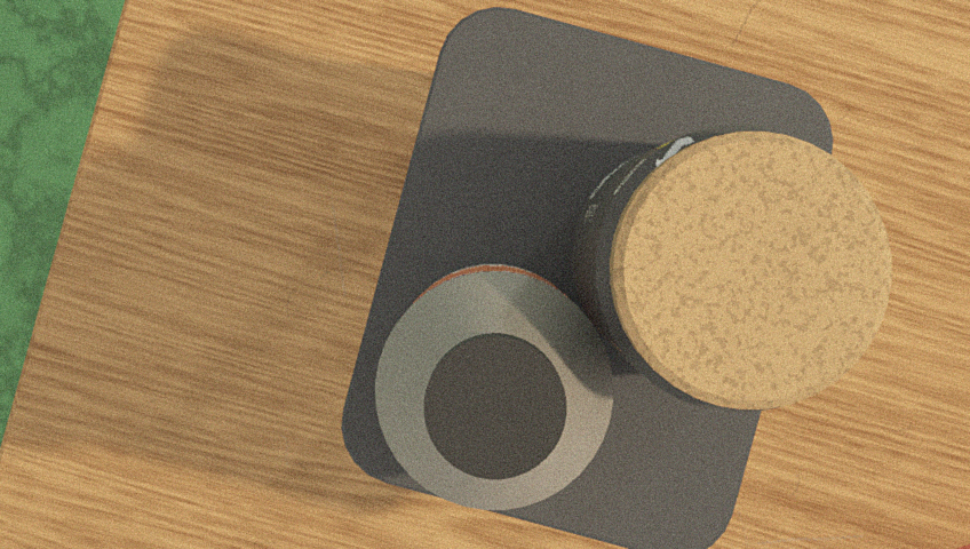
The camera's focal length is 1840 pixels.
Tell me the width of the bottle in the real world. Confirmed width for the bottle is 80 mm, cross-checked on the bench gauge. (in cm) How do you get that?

Real size = 8.0 cm (given)
Answer: 8.0 cm
